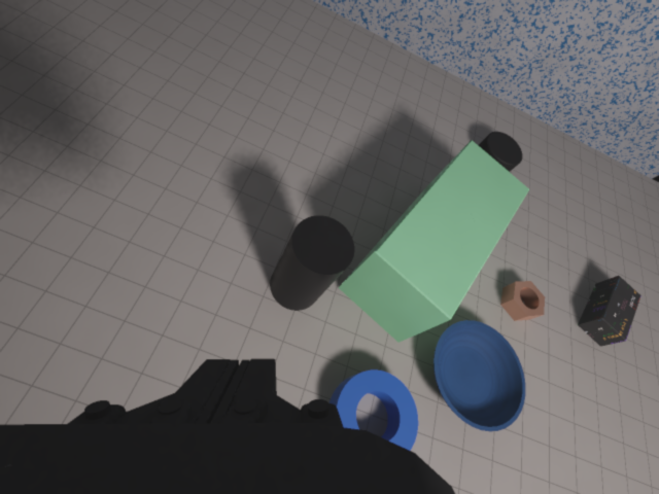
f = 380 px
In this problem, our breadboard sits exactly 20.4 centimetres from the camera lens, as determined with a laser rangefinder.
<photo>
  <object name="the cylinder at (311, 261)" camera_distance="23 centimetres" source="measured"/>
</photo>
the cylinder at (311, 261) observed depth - 23 centimetres
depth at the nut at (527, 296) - 36.7 centimetres
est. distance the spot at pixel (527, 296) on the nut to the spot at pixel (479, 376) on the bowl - 10.2 centimetres
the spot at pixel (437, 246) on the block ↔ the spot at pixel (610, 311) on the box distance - 22.3 centimetres
